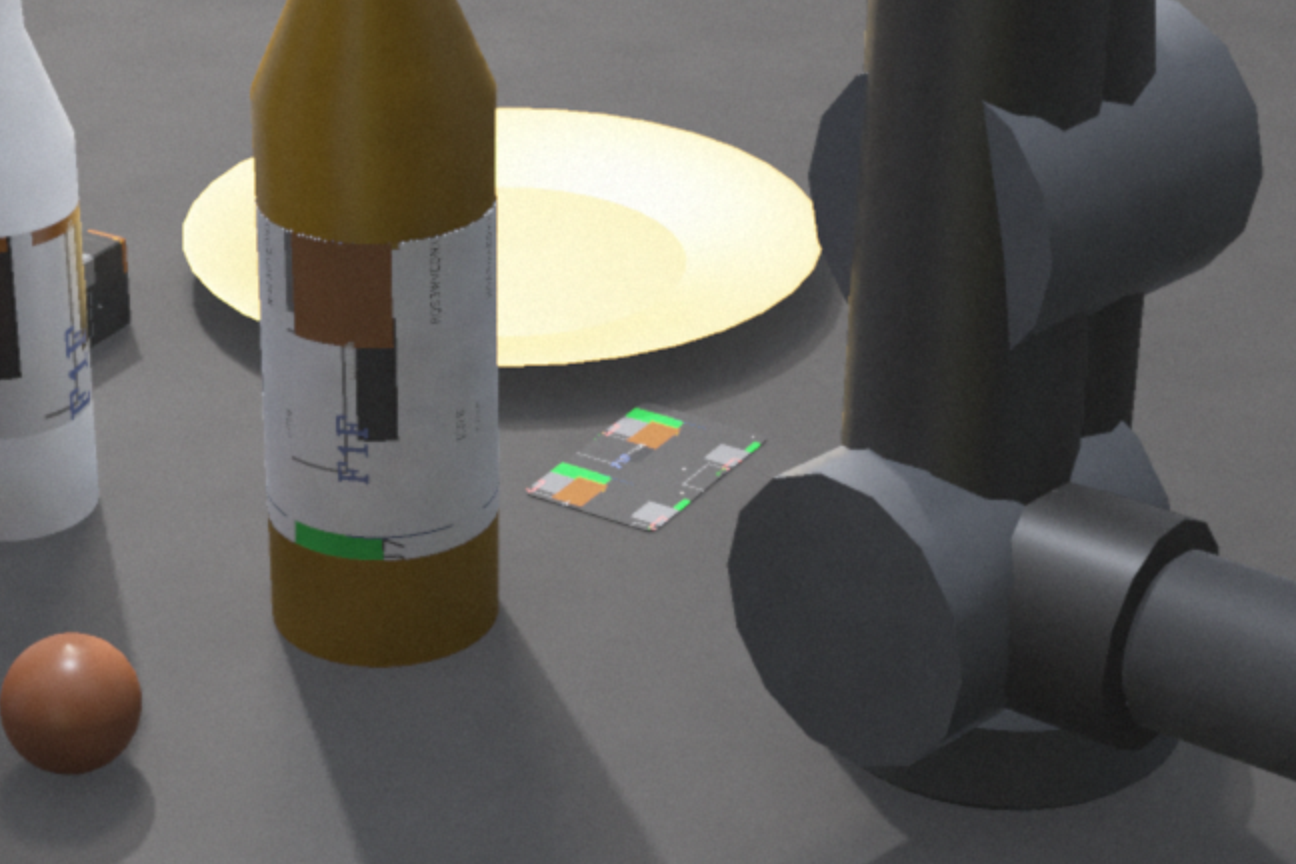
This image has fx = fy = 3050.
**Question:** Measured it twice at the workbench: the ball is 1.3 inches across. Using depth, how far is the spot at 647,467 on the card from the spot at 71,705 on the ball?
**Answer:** Approximately 8.7 inches

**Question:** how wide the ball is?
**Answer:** 1.3 inches

